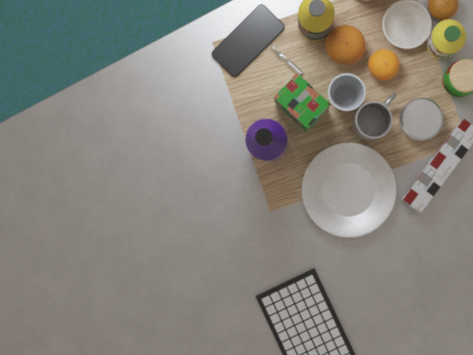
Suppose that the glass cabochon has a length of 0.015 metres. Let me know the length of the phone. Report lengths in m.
0.15 metres
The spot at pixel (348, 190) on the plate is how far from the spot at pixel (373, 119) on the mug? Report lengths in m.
0.15 metres
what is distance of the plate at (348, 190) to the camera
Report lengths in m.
1.98 metres
